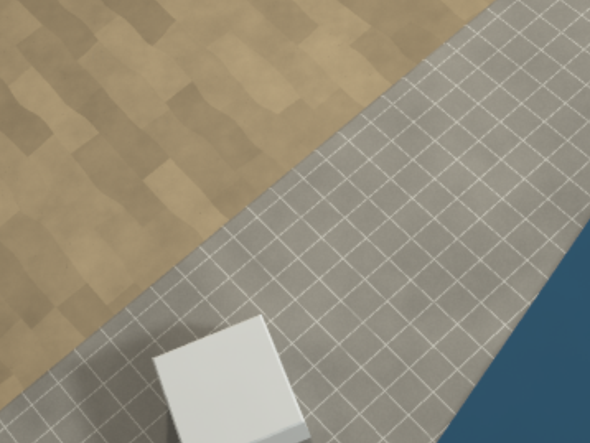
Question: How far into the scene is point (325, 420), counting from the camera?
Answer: Around 36.9 cm

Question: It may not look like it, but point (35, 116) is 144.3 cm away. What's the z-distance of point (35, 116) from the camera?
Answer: 144.3 cm

